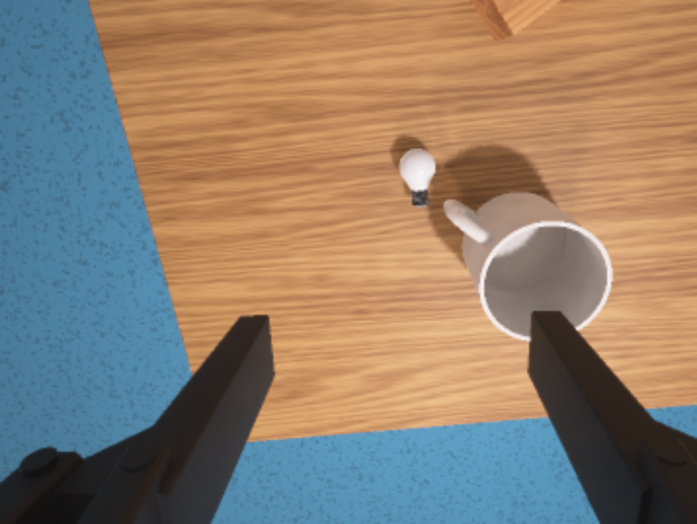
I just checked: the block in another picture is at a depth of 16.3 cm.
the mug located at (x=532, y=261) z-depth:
37.8 cm
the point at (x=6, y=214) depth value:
108.4 cm
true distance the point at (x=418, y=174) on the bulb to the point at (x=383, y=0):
12.9 cm
